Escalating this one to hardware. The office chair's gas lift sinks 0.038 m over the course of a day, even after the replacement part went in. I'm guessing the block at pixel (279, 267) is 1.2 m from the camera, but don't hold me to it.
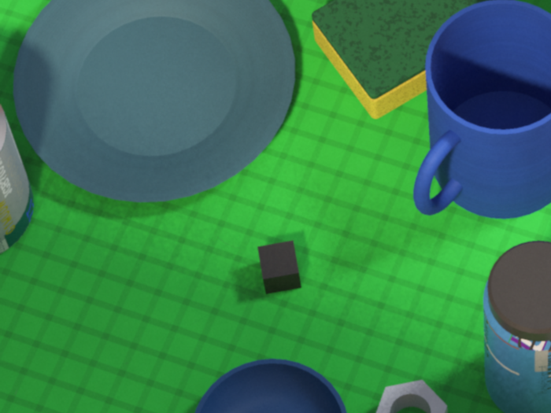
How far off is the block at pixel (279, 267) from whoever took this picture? It's roughly 1.6 m from the lens.
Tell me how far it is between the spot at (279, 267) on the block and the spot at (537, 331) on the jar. I get 0.2 m.
